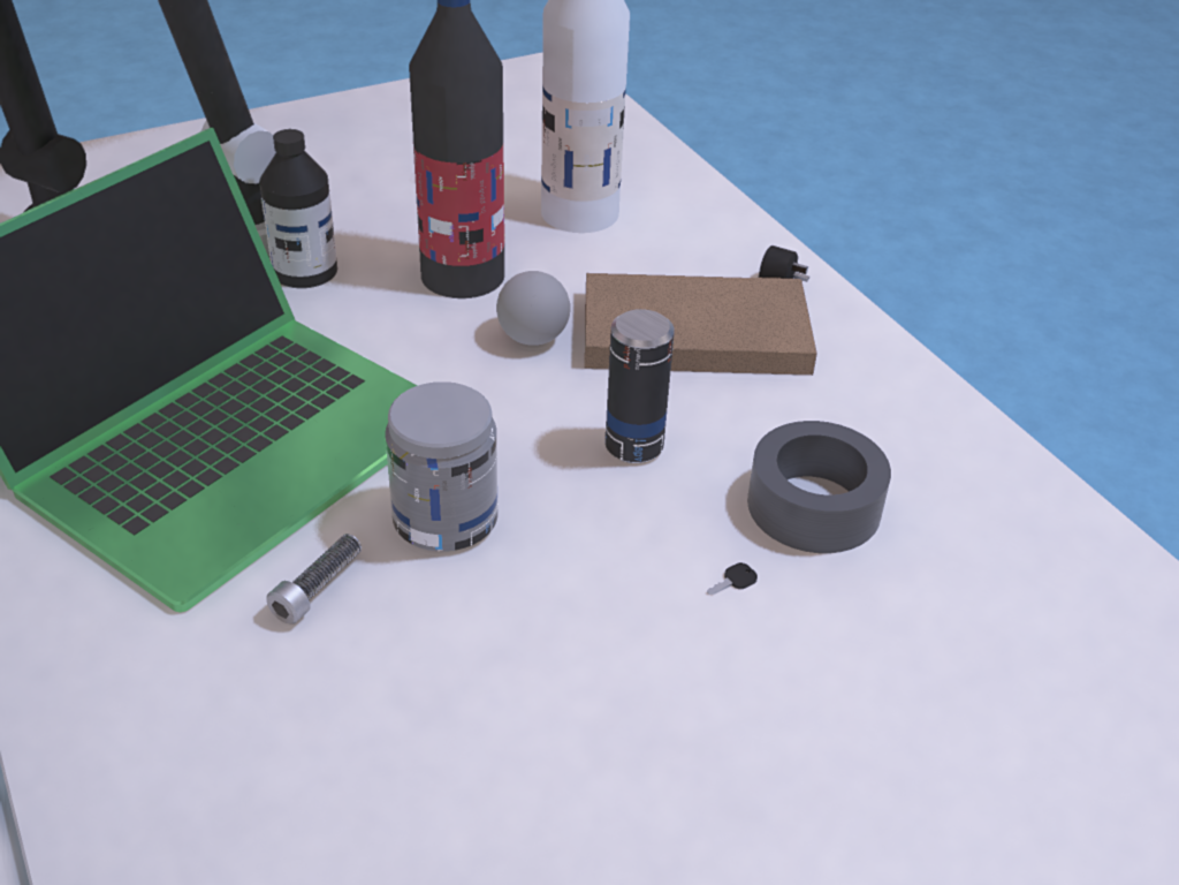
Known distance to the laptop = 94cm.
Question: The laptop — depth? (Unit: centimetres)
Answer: 94cm.

